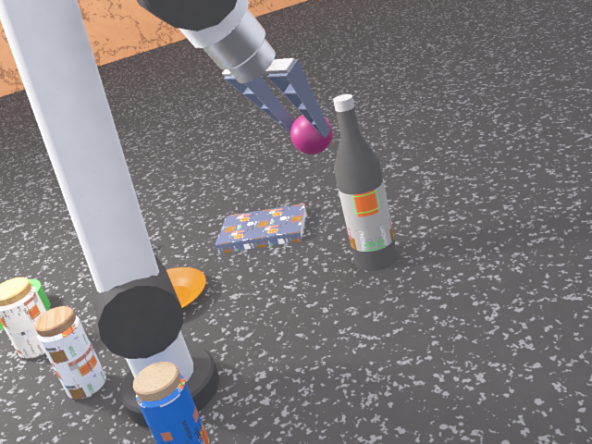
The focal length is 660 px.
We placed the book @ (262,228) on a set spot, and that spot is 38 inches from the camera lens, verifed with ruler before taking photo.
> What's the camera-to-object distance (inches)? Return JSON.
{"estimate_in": 38}
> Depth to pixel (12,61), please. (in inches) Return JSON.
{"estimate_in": 92.8}
